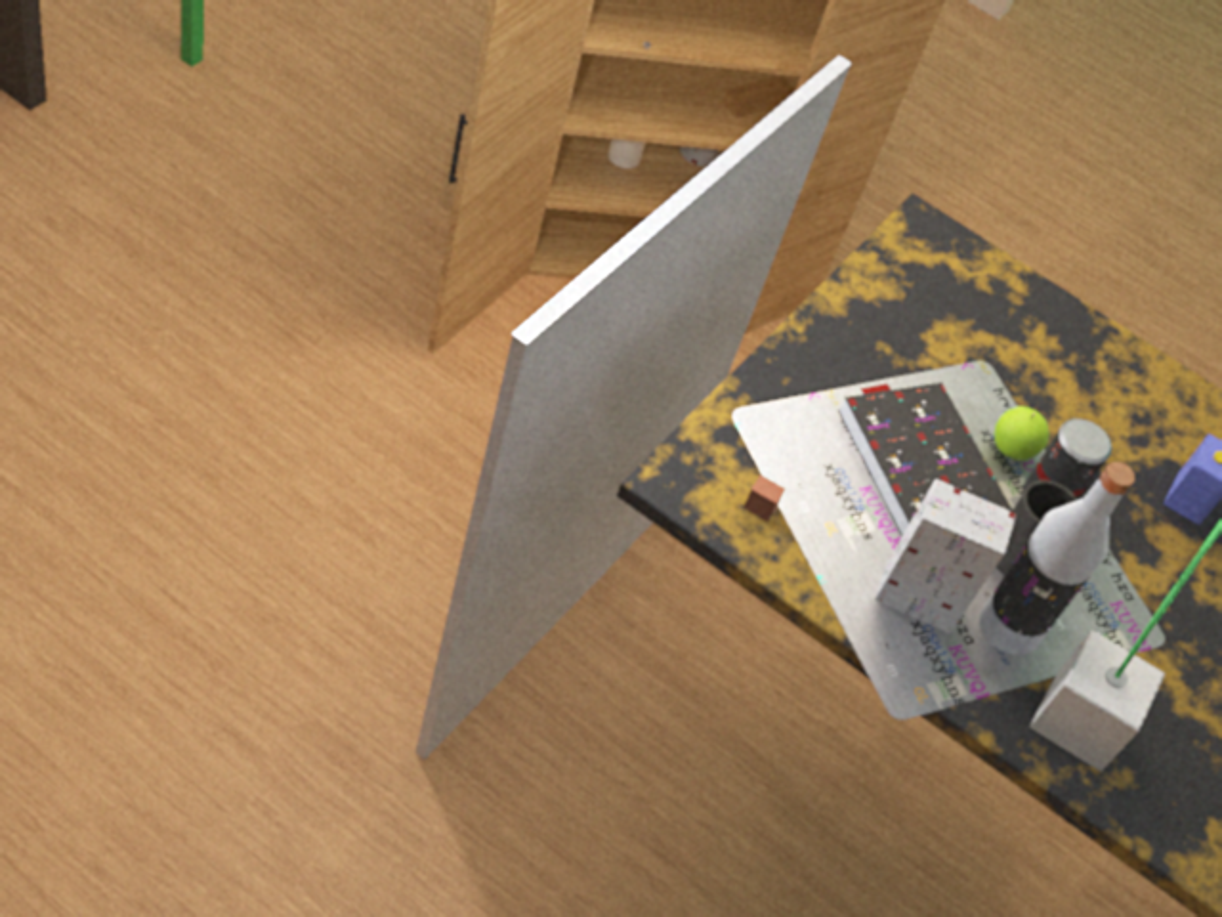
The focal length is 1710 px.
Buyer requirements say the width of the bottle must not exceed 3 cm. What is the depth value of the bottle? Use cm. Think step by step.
Real span ≈ 7.3 cm
Endpoints: (1033, 537), (1090, 576)
Span in the image = sqrt((1090 - 1033)^2 + (576 - 537)^2) = 69 px
Depth = focal length * real span / span in the image = 1710 * 7.3 / 69 = 180.9 cm
